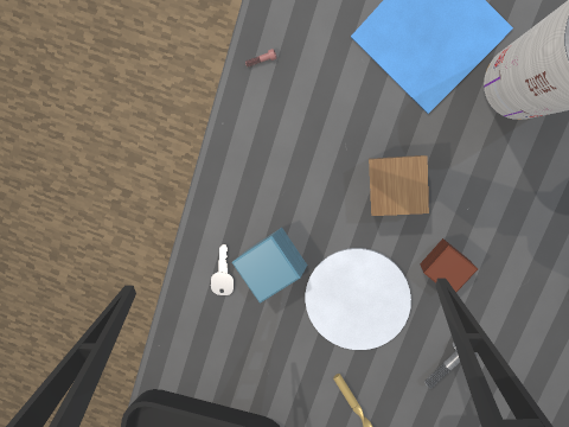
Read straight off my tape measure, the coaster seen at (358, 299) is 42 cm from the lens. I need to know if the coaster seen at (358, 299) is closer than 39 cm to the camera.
No.

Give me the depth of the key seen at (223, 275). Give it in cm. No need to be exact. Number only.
45

